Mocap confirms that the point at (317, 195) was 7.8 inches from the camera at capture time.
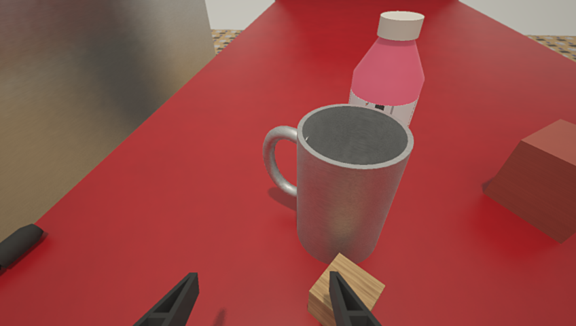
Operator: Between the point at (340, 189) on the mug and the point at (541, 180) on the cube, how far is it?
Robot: It comes to 9.2 inches.
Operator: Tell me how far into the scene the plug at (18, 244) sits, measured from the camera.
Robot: The camera is 10.2 inches from the plug at (18, 244).
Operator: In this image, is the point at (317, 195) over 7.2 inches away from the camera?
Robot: Yes.
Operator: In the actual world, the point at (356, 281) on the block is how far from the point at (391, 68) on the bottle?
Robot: It comes to 7.8 inches.
